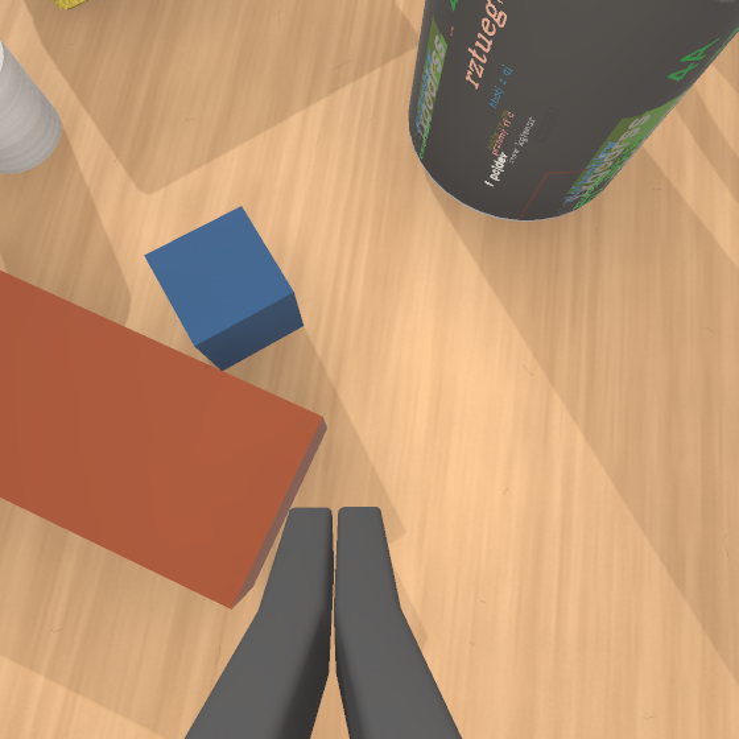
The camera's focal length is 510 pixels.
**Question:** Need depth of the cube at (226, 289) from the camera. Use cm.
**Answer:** Approximately 13 cm.

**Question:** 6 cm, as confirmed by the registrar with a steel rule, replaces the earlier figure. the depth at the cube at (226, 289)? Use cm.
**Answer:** 6 cm.

